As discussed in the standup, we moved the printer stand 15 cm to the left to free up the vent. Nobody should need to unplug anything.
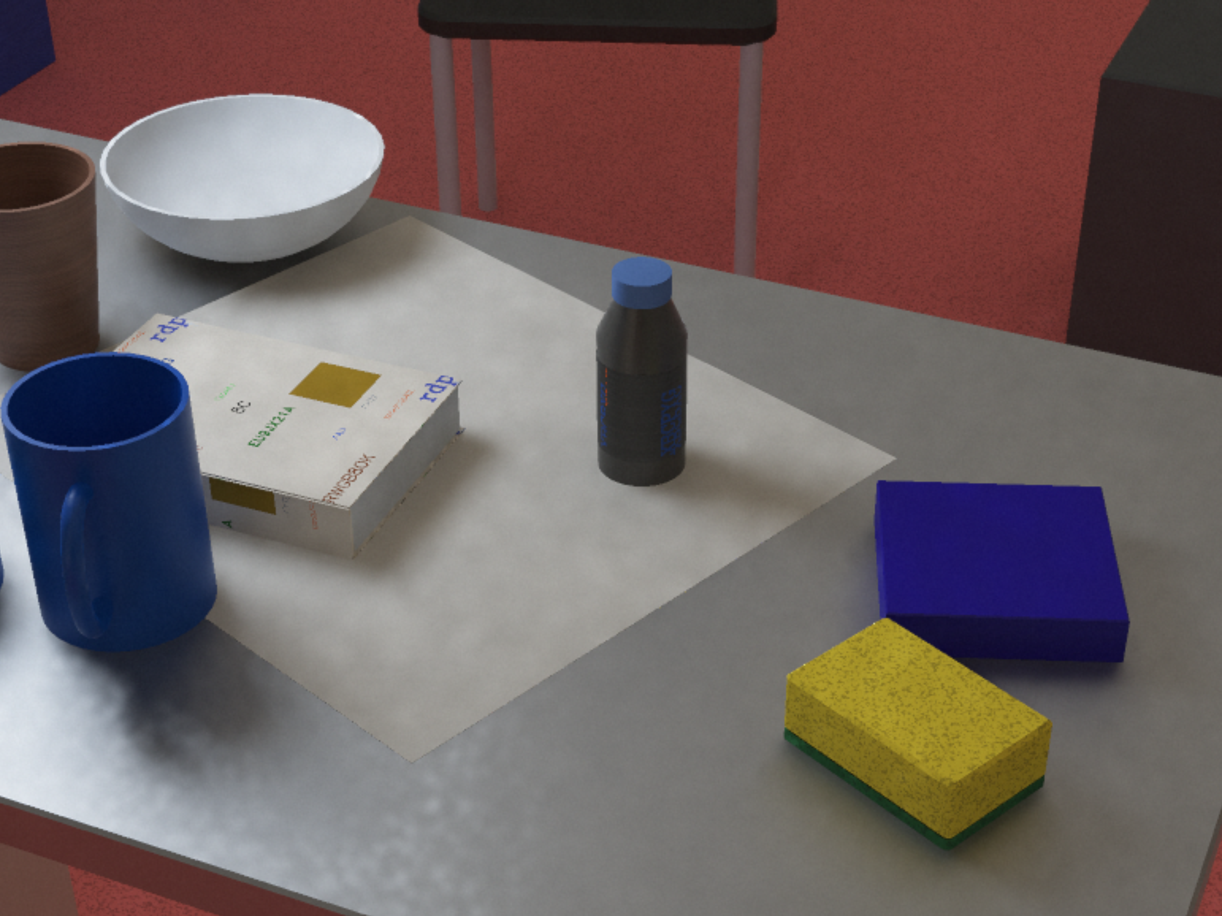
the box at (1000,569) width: 11.5 cm
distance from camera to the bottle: 111.1 cm
